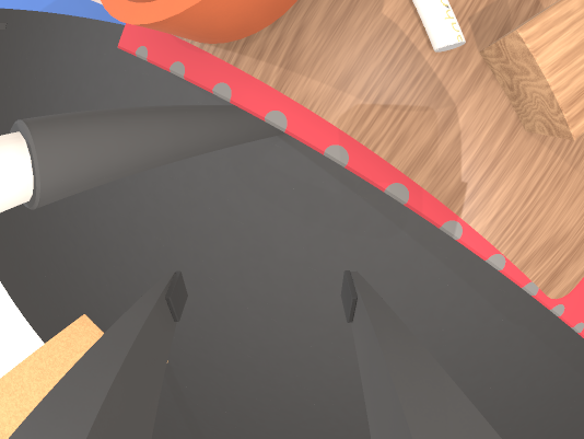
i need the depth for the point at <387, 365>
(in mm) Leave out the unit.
70
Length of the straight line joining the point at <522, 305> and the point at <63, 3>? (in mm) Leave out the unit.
1531
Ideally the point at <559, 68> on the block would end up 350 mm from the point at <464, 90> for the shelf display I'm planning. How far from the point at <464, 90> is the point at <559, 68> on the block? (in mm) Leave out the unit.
47
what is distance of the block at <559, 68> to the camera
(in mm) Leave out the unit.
53
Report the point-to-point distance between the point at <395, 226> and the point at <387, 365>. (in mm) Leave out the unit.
866
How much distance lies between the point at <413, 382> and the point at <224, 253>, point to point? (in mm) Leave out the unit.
1098
